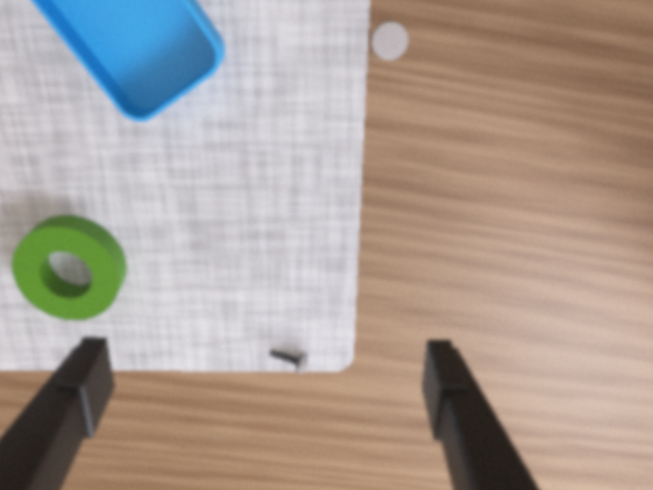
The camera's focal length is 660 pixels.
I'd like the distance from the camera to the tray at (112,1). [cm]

34.9

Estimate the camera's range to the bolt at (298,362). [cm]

44

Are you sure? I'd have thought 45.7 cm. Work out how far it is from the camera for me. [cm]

44

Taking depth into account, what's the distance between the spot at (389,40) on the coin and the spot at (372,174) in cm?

7.6

